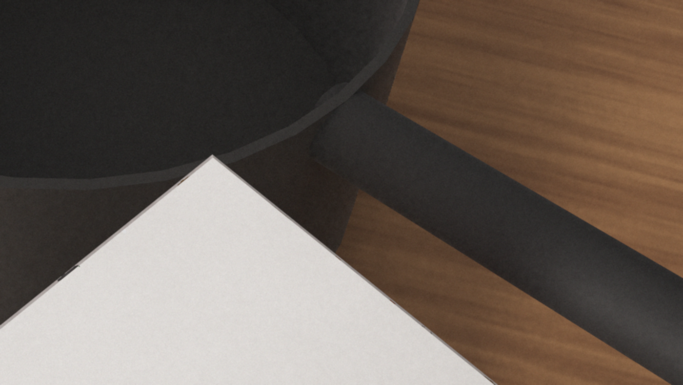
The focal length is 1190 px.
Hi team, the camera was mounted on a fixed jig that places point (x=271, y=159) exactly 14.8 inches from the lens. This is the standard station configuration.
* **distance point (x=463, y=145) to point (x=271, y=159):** 8.3 inches
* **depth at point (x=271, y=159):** 14.8 inches
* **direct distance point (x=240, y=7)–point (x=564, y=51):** 6.7 inches
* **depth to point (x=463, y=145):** 22.5 inches
